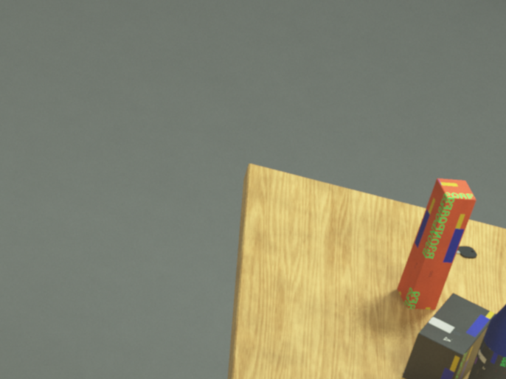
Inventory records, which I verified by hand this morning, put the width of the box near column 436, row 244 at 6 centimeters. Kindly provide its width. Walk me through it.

True size ≈ 6.0 cm (as stated)
No estimate is needed, so the answer is 6.0 cm.
